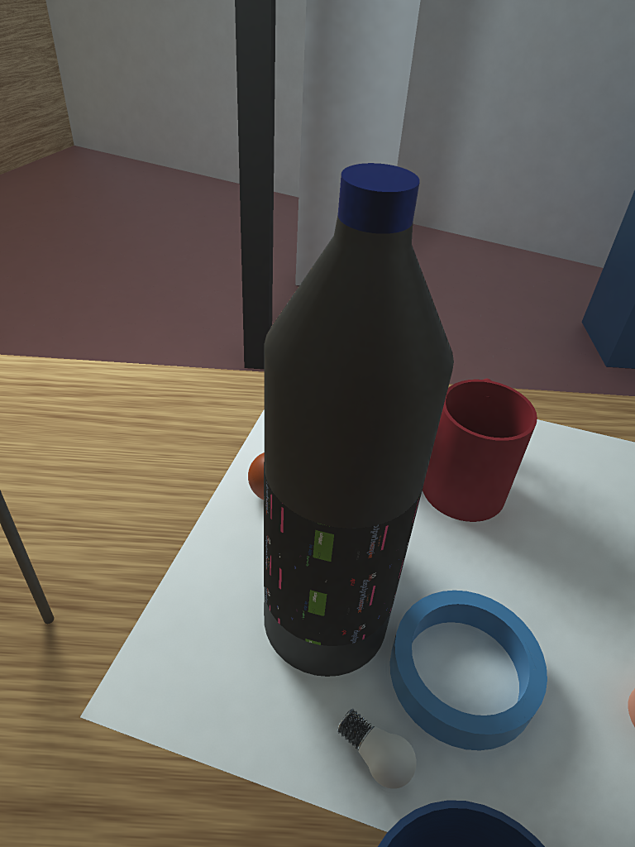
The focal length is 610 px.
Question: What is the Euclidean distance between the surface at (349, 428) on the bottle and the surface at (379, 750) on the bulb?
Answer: The Euclidean distance from the surface at (349, 428) on the bottle to the surface at (379, 750) on the bulb measures 206mm.

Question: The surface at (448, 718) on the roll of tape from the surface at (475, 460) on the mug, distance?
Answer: The 3D distance between the surface at (448, 718) on the roll of tape and the surface at (475, 460) on the mug comes to 185mm.

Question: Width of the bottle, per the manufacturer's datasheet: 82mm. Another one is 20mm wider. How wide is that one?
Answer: It works out to 102mm.

